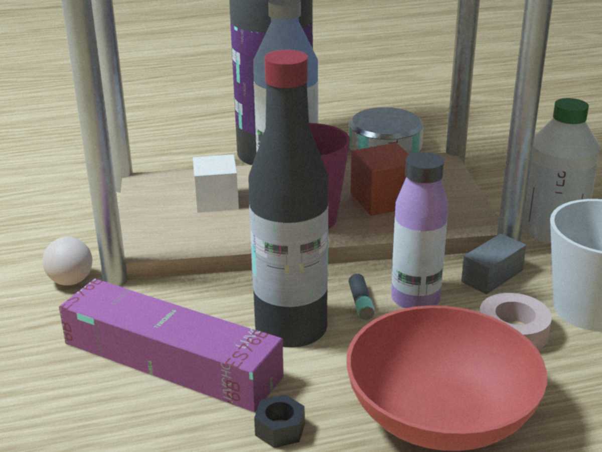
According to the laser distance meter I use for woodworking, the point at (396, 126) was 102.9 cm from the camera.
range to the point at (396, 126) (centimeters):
102.9
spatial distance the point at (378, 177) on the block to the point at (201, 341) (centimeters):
27.7
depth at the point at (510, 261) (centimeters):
80.5
